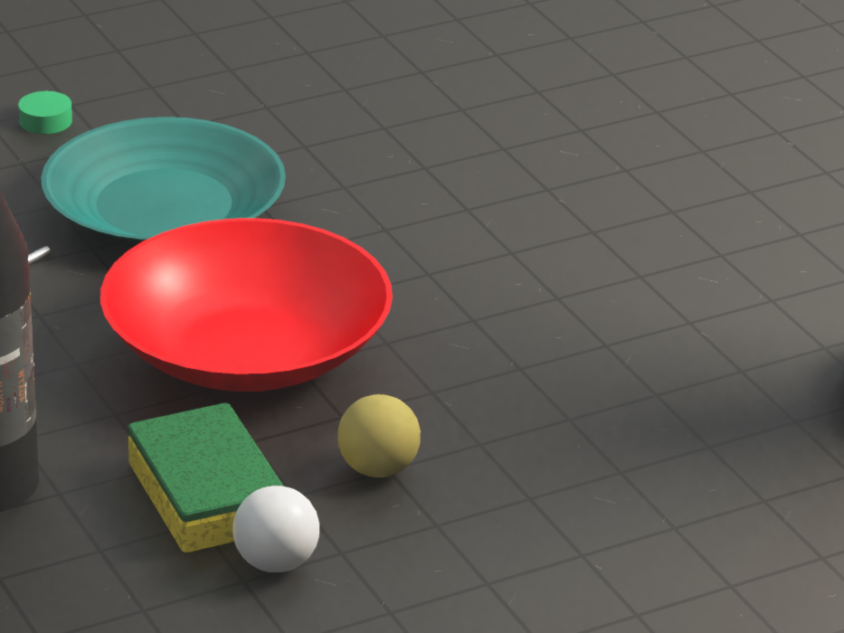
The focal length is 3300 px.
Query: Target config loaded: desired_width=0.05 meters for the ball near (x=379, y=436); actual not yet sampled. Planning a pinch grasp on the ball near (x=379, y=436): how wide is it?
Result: 0.04 meters.
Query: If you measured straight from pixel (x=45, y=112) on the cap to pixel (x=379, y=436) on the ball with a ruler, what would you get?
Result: 0.42 meters.
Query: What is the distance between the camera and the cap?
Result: 2 meters.
